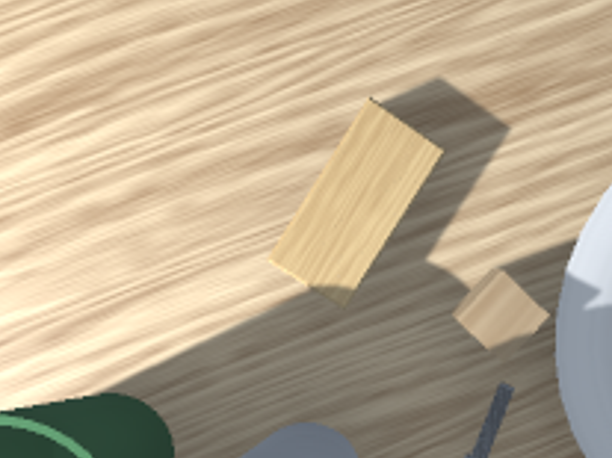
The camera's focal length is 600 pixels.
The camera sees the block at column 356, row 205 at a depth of 10 in.
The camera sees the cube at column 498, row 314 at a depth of 9 in.
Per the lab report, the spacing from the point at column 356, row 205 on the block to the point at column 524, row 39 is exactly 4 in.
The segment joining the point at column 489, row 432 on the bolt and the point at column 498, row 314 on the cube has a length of 2 in.
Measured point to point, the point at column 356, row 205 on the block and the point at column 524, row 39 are 4 in apart.
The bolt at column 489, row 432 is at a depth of 10 in.
